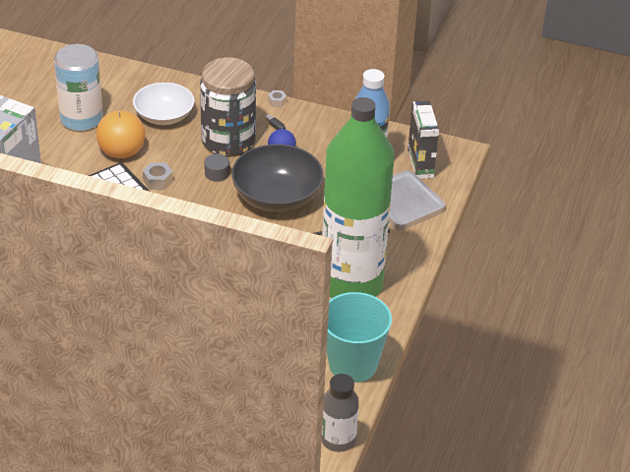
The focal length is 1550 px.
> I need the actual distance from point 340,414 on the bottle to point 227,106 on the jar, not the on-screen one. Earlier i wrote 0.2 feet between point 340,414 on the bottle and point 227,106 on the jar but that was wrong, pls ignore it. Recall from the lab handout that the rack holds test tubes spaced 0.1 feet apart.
1.9 feet
